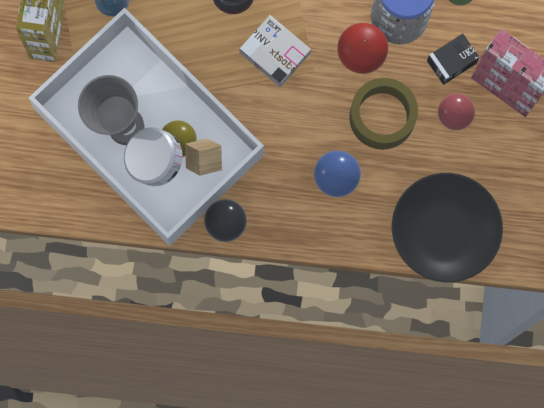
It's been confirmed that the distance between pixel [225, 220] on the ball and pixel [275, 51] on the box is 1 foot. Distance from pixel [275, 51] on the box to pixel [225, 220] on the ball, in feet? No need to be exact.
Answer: 1 foot
